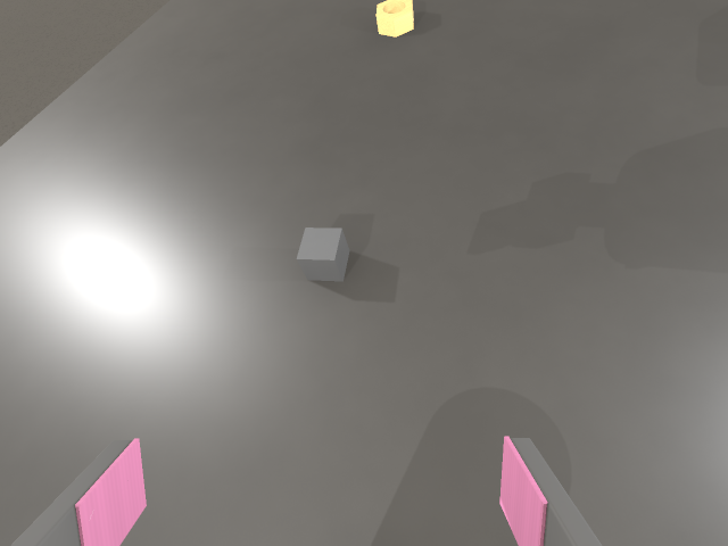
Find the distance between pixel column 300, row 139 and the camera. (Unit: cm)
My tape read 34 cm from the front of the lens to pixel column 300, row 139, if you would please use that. 34 cm.
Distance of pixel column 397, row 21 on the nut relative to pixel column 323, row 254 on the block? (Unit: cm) ~25 cm.
